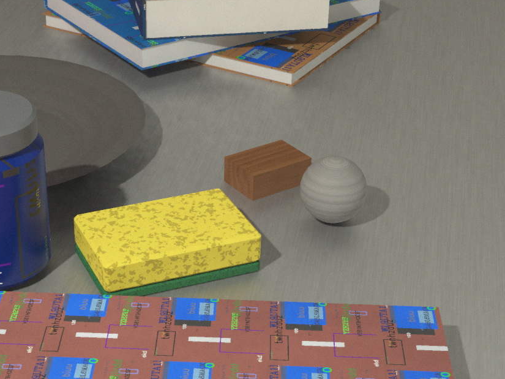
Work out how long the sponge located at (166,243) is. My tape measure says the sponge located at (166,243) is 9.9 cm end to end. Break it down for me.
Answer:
Physical size = 9.9 cm, as given
Answer: 9.9 cm
